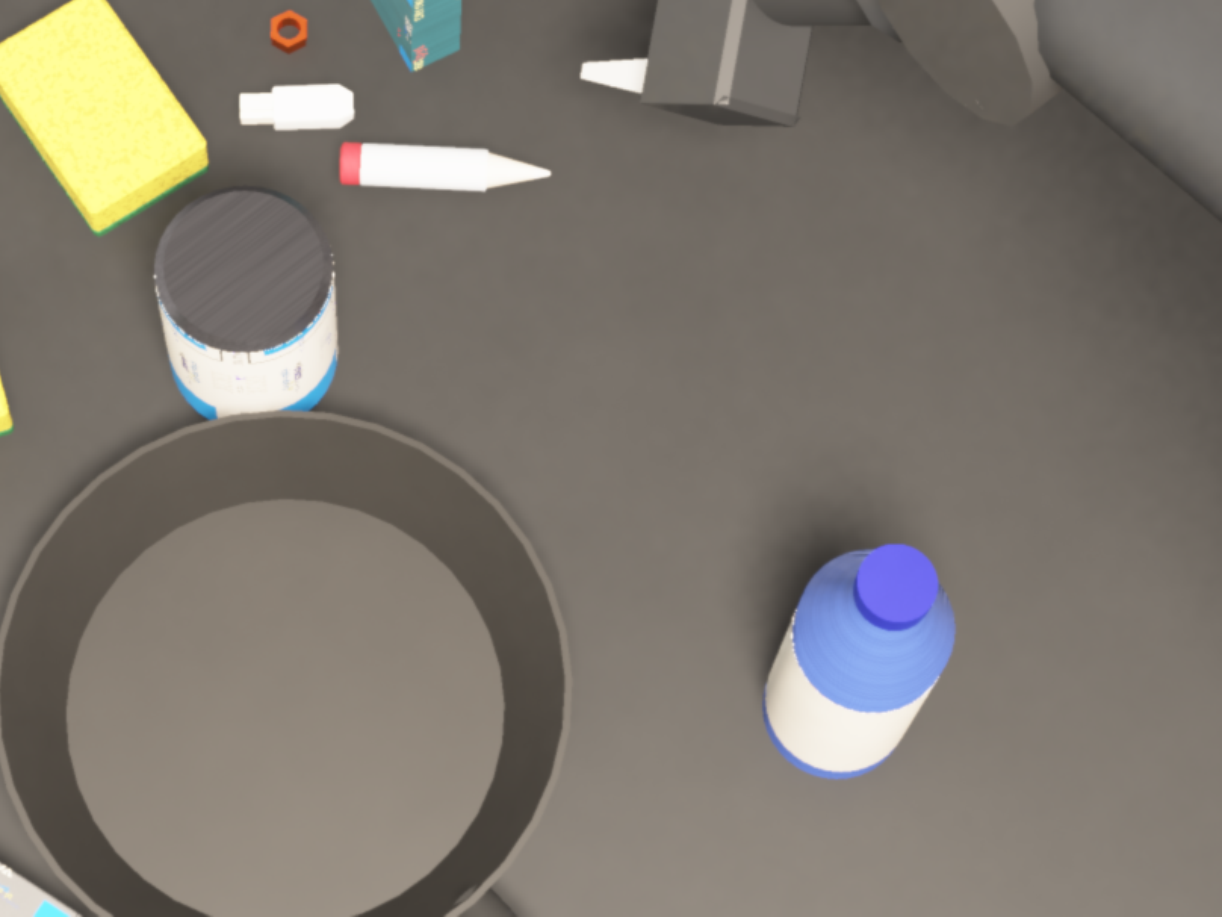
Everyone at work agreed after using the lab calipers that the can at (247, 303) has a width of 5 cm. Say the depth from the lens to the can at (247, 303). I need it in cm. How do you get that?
Actual size ≈ 5.0 cm, as given
Opposite edges: (160, 309), (333, 292)
Apparent size = sqrt((333 - 160)^2 + (309 - 292)^2) = 174 px
Focal length ≈ 3350 px
Distance from the camera = focal length * actual size / apparent size = 3350 * 5.0 / 174 = 96.3 cm
